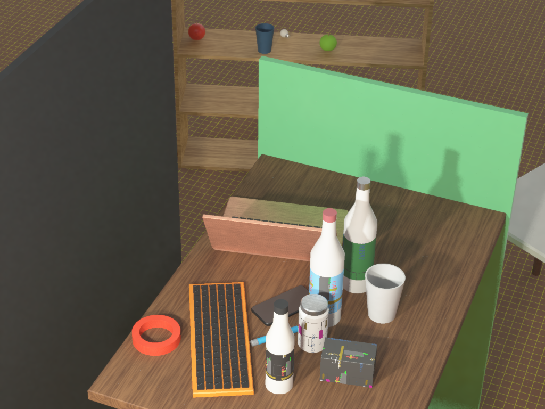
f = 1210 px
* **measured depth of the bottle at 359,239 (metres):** 2.76
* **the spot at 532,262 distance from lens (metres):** 4.2
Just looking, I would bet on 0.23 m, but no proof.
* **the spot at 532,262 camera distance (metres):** 4.2
